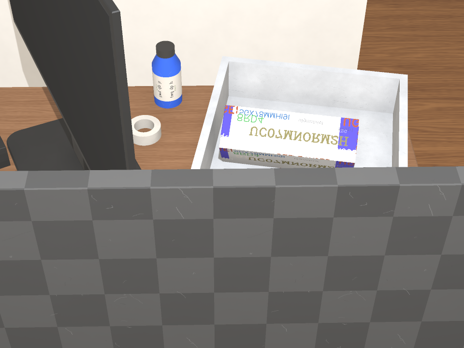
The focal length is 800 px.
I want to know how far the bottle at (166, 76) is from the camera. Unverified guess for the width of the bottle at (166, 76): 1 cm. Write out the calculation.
Actual size ≈ 4.6 cm
Opposite edges: (152, 75), (180, 73)
Size in pixels = √((180 − 152)² + (75 − 73)²) = 28 px
Distance from the camera = focal length × actual size / size in pixels = 800 × 4.6 / 28 = 131.4 cm
